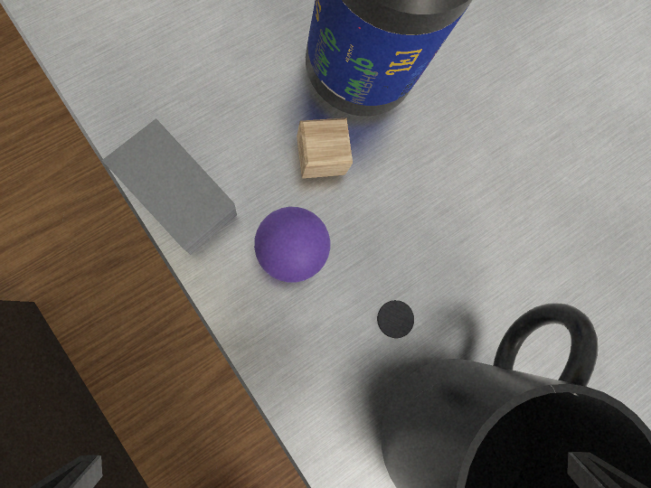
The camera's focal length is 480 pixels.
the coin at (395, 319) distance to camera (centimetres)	27
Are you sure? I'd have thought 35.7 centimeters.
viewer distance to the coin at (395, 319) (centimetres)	27
